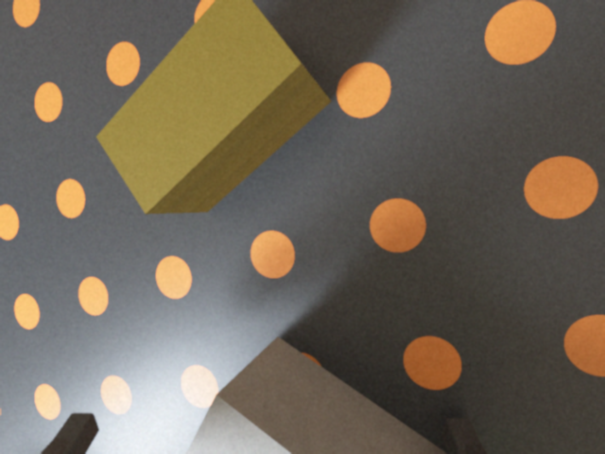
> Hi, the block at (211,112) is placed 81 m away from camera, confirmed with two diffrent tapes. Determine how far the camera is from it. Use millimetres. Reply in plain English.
It looks closer to 81 mm, so I'd double-check that 81 m.
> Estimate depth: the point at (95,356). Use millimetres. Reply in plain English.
Around 135 mm.
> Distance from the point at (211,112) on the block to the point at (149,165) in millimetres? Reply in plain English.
Somewhere around 22 mm.
